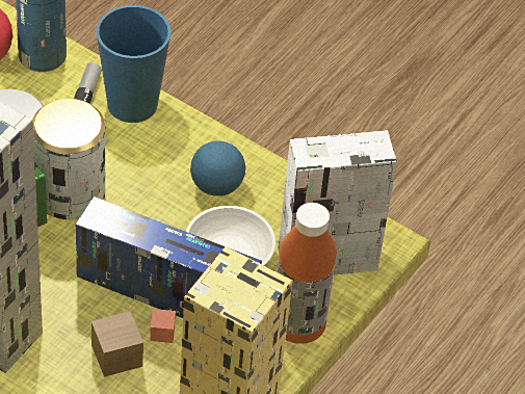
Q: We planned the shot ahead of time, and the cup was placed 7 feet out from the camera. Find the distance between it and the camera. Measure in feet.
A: 7 feet
